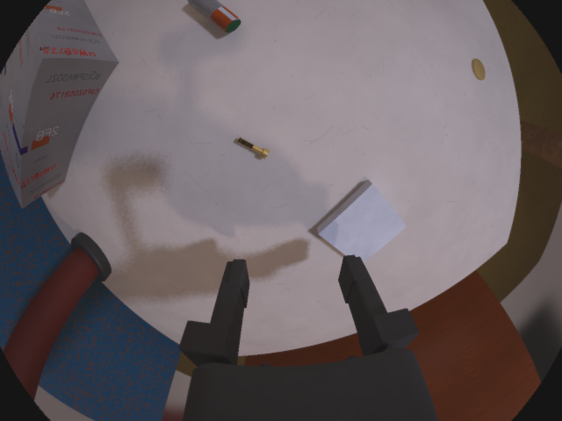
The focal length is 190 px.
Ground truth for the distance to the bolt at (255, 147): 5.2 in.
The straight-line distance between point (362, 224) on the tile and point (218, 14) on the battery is 7.7 in.
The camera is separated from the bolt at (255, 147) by 5.2 in.
